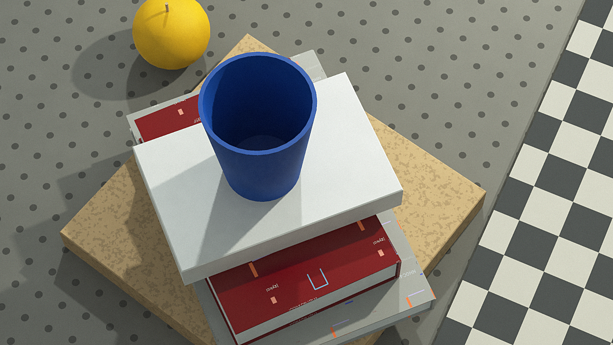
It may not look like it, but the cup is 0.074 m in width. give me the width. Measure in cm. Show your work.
Real span ≈ 7.4 cm, as given
So the width is 7.4 cm.
